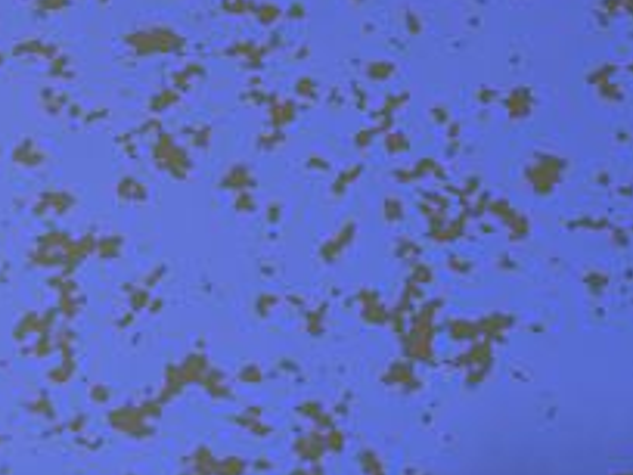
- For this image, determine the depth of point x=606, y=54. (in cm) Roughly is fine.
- 23 centimeters.
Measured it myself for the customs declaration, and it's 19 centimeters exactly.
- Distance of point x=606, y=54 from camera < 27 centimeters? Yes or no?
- Yes.
